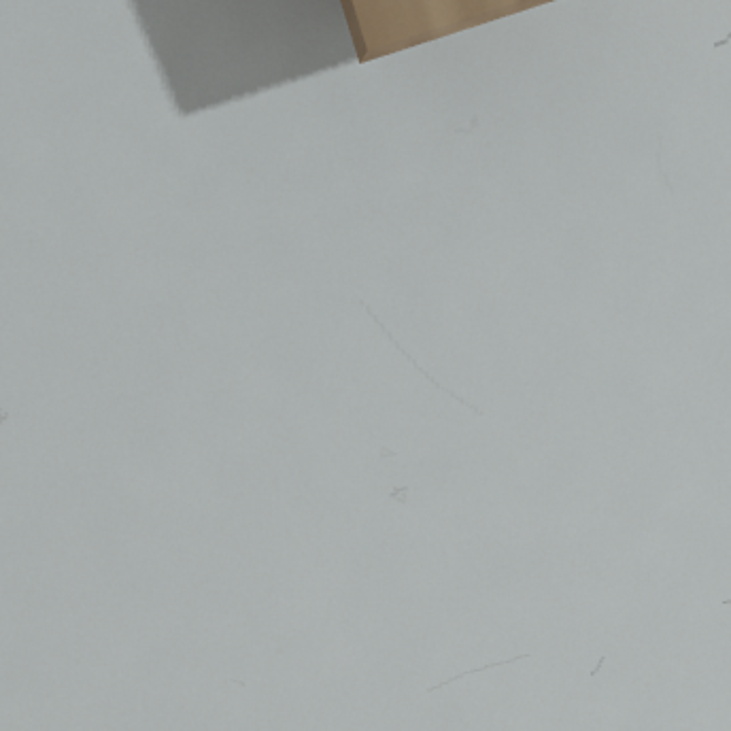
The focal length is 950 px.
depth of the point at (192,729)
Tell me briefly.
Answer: I'd say 190 millimetres.
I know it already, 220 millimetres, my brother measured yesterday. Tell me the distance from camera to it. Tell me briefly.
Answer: The stated value is 220 millimetres.
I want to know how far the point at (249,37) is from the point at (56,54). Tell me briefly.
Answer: Straight line: 29 millimetres.
